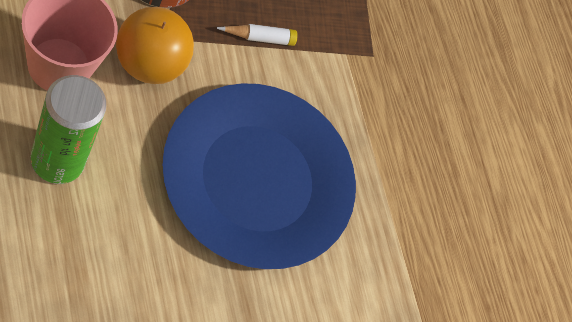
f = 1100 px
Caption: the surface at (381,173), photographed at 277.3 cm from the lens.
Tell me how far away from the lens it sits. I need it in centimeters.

277.3

